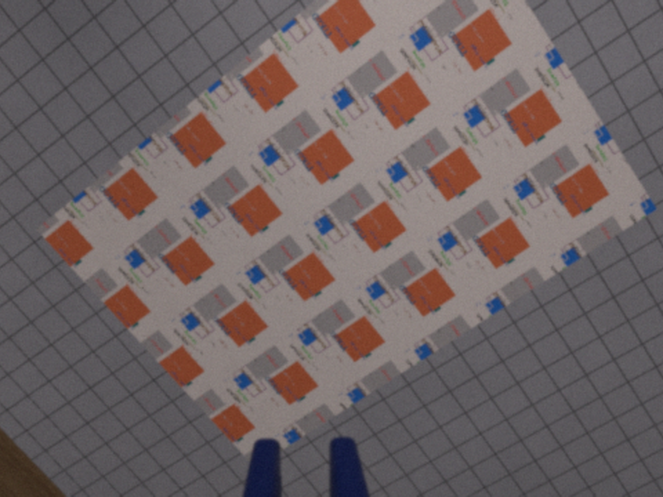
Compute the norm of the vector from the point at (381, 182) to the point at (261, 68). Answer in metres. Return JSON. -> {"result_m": 0.093}
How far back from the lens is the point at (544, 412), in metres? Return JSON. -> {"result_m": 0.435}
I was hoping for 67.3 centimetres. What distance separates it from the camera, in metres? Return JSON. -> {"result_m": 0.435}
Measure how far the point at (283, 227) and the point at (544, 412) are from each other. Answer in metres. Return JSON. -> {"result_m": 0.207}
